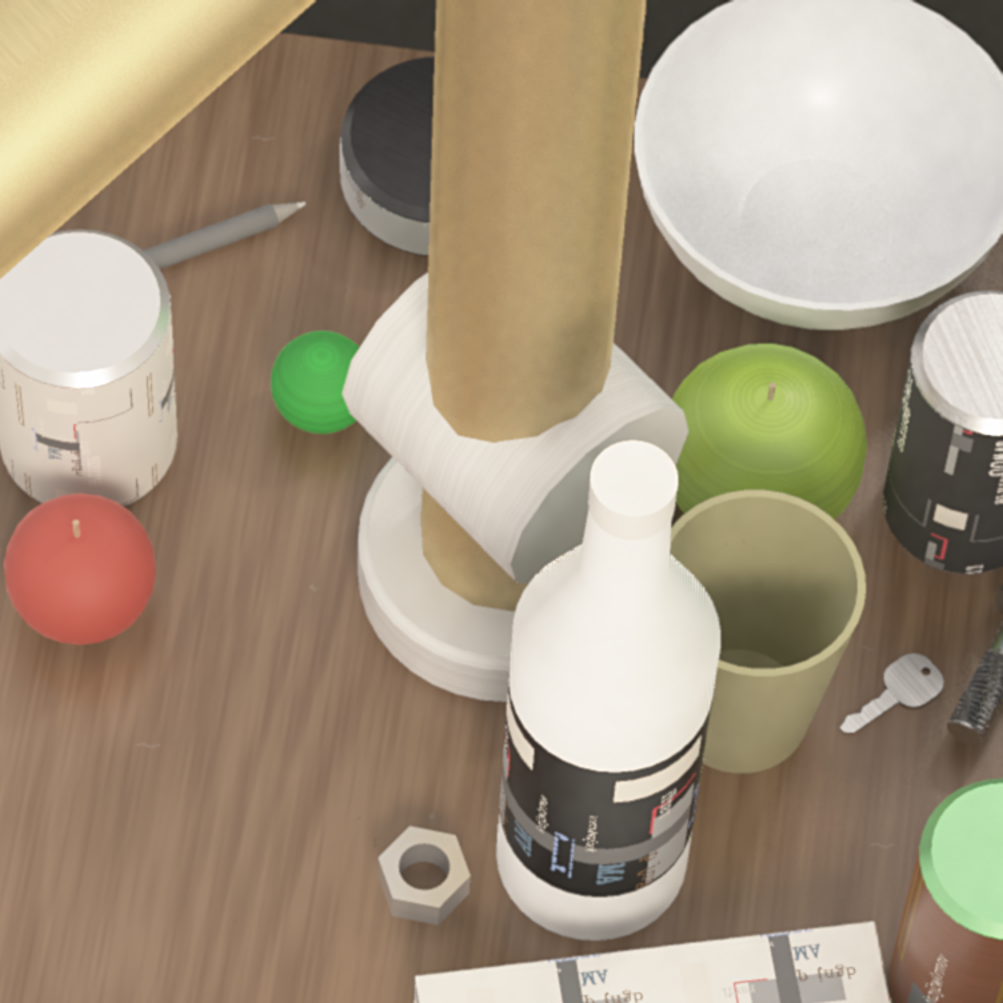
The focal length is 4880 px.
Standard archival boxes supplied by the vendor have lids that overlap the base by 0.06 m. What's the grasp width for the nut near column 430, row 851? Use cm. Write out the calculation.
Distance from the camera ≈ 192.2 cm
Edges: (378, 866), (469, 884)
Span in pixels = √((469 − 378)² + (884 − 866)²) = 93 px
True span = distance from the camera × span in pixels / focal length = 192.2 × 93 / 4880 = 3.7 cm
